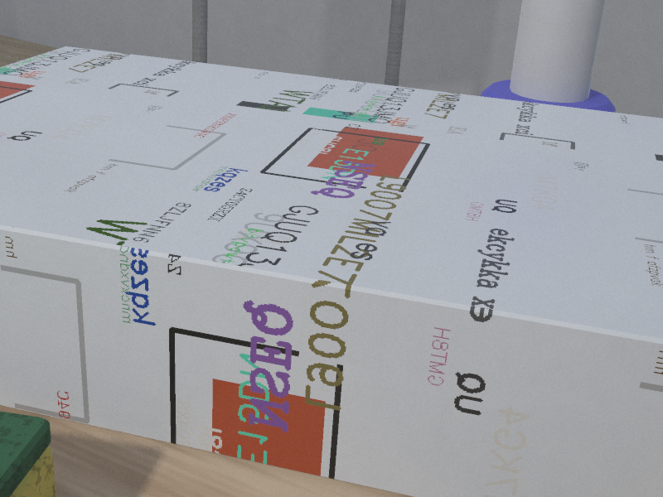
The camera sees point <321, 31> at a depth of 321.2 cm.
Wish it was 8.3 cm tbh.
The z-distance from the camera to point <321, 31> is 321.2 cm.
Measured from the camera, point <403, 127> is 30.5 cm away.
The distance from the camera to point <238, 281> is 19.3 cm.
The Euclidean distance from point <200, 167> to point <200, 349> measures 6.8 cm.
